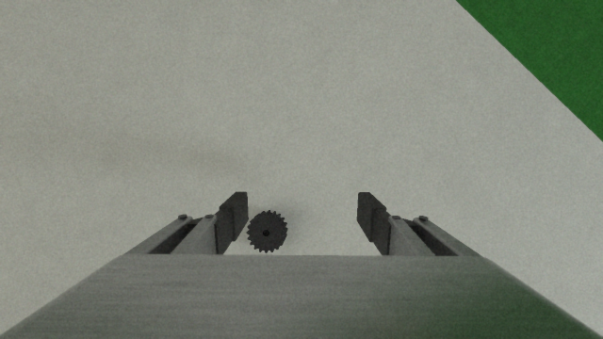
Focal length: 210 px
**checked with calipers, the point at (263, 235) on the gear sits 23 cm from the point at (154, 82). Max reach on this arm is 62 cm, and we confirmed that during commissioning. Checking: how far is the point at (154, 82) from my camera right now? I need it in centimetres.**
about 25.8 cm

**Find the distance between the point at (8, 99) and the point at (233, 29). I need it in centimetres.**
about 30.5 cm

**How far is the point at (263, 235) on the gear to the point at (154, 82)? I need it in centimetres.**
23 cm

